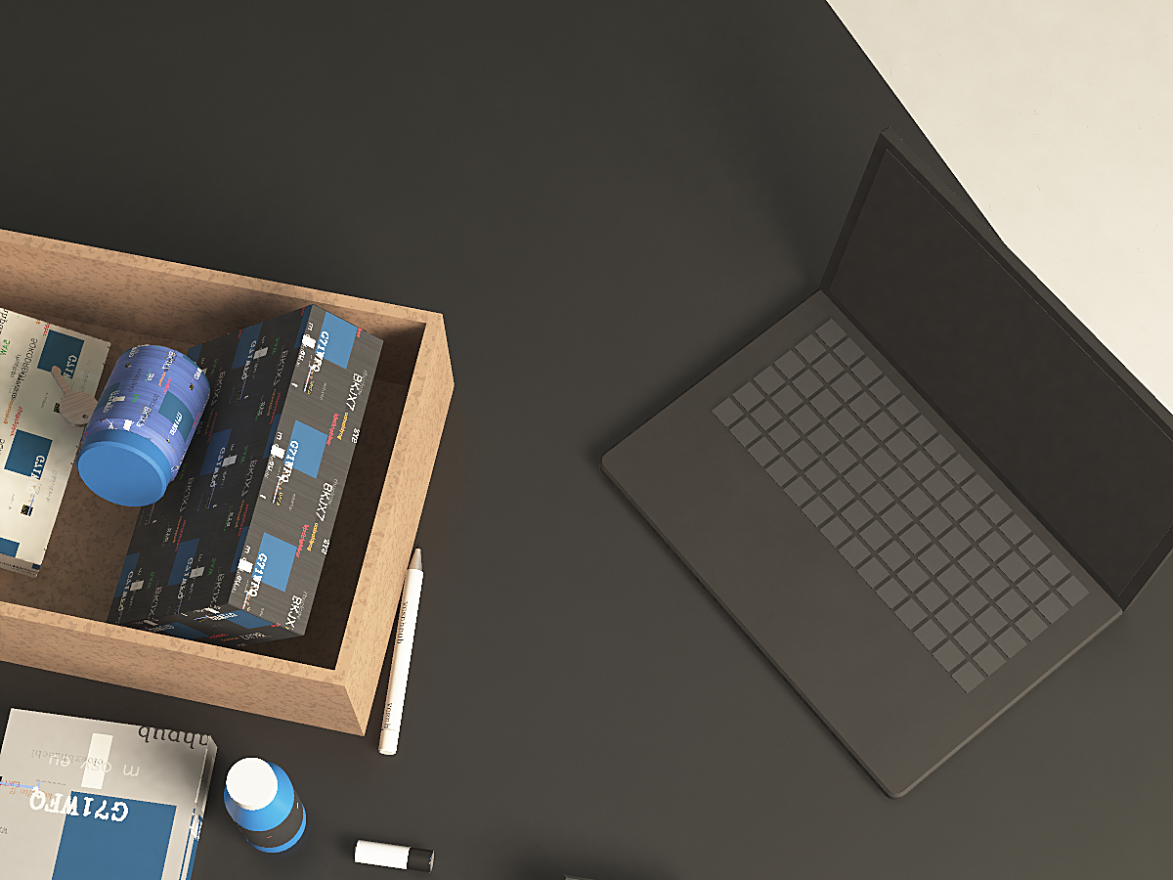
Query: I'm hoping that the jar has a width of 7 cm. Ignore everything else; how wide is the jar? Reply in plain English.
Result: Roughly 6 cm.
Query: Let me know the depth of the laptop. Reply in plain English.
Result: I'd estimate 169 cm.
